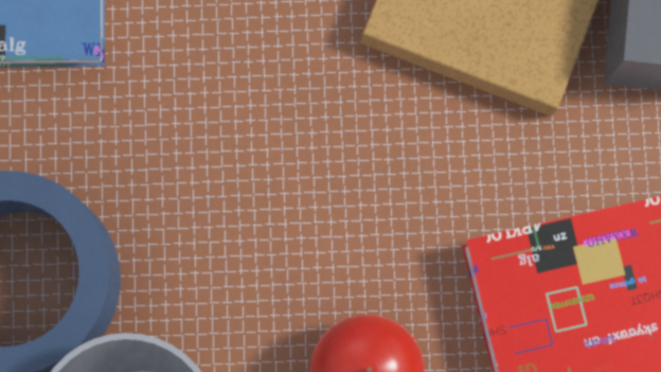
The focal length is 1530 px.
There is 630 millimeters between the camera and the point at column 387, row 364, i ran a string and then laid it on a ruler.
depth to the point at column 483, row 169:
687 millimeters
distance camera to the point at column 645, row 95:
693 millimeters
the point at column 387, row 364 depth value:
630 millimeters
